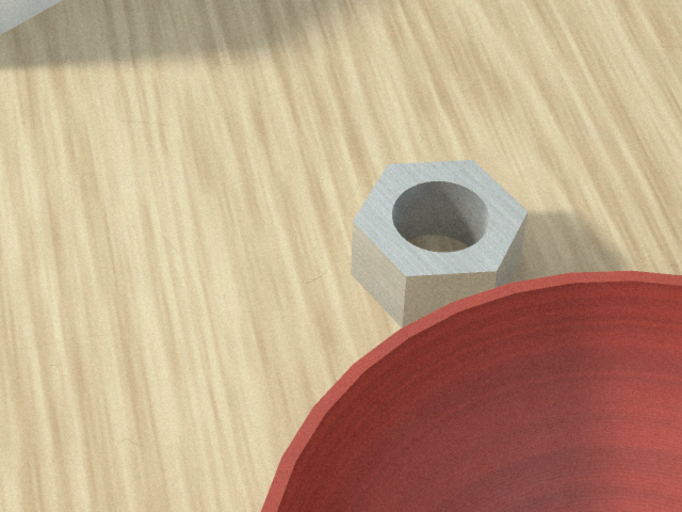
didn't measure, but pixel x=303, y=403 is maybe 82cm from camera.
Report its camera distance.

38.1cm.

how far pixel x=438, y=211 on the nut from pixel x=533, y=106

6cm.

